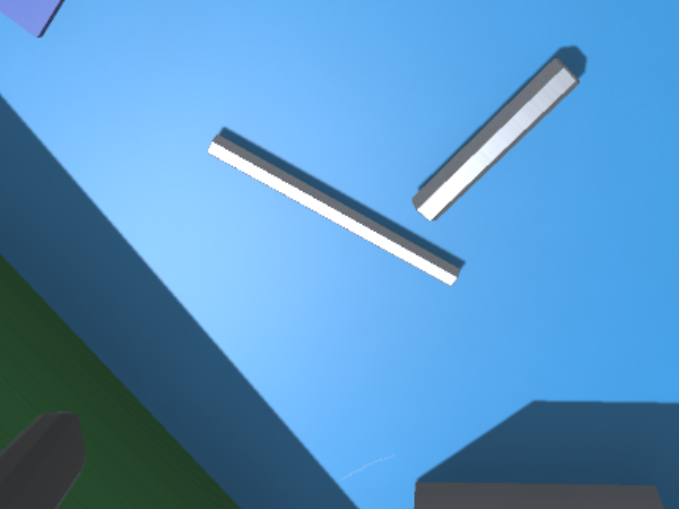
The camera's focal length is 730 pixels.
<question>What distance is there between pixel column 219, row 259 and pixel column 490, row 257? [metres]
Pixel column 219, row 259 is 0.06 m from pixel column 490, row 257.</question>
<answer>0.06 m</answer>
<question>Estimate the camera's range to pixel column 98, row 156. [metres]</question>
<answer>0.16 m</answer>
